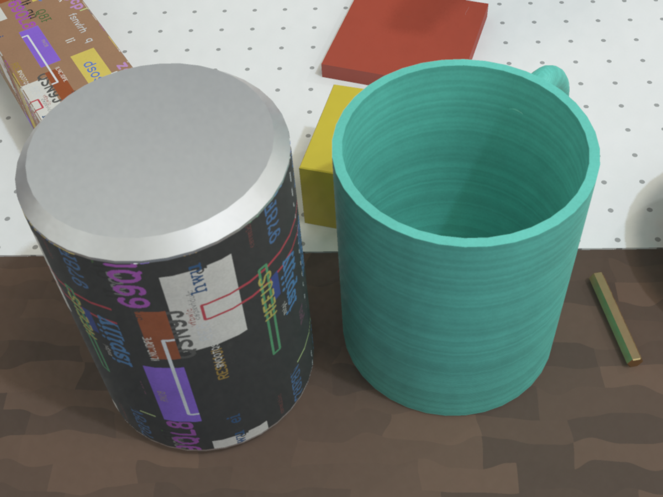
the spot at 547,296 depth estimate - 26 cm
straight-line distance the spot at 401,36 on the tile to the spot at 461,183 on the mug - 13 cm
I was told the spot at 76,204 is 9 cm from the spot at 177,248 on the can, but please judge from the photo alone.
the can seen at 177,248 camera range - 22 cm
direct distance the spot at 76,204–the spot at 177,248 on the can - 3 cm
